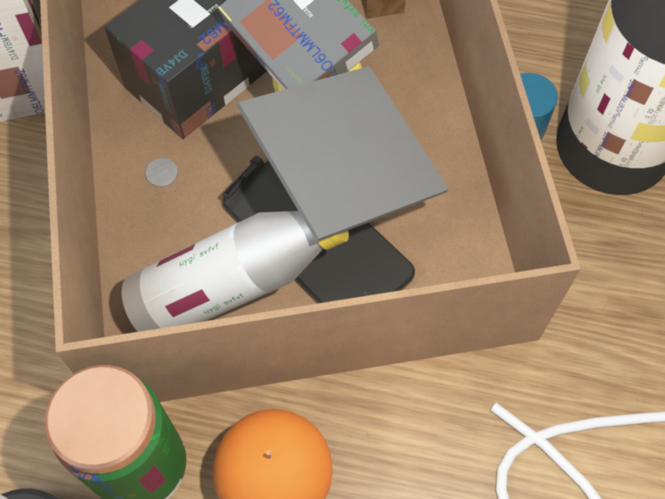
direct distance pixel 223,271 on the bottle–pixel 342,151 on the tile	10.6 centimetres
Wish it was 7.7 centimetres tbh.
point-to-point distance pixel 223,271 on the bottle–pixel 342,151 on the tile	10.6 centimetres
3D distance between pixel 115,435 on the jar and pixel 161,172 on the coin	25.6 centimetres
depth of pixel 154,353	54.1 centimetres
